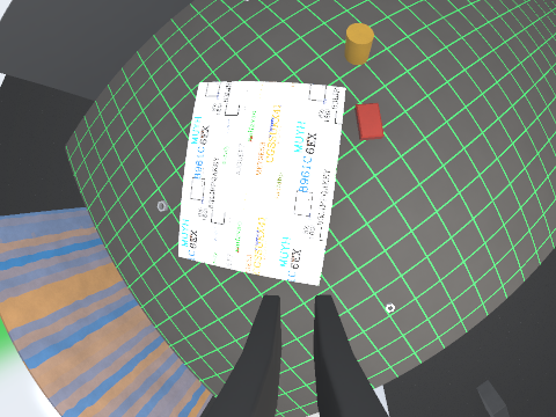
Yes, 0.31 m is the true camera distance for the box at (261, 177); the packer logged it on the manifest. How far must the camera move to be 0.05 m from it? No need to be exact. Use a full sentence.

That would be 0.26 m.

